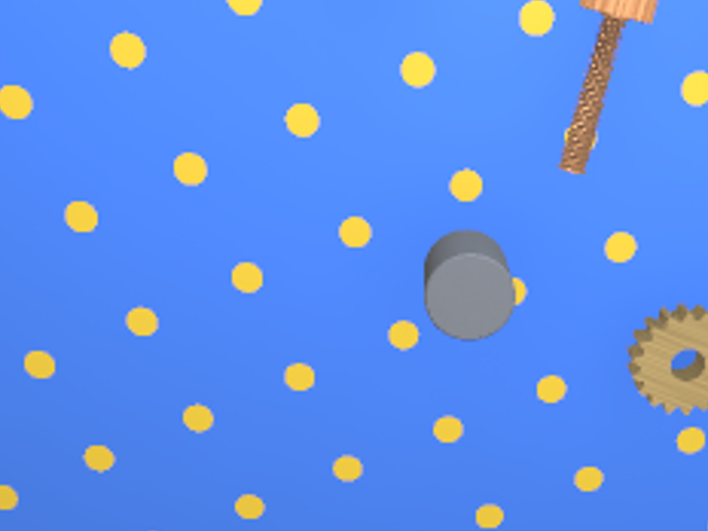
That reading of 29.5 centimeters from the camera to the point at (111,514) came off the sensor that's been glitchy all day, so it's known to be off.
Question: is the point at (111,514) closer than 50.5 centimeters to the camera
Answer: Yes

